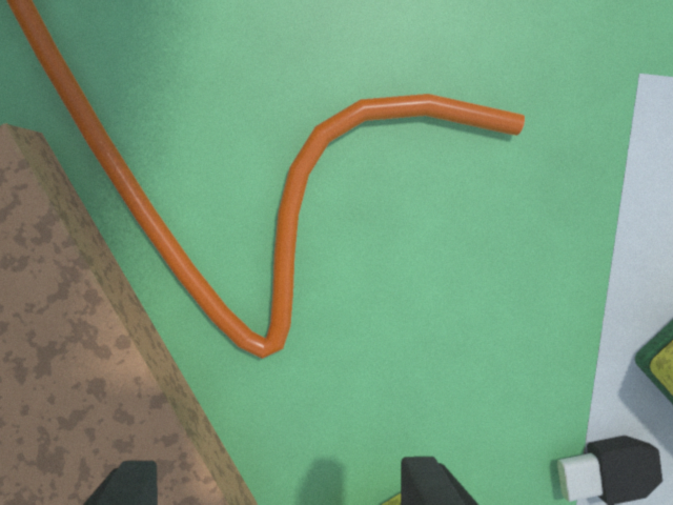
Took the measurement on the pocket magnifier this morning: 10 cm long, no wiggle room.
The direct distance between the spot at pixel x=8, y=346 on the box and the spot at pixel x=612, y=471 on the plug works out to 16 cm.
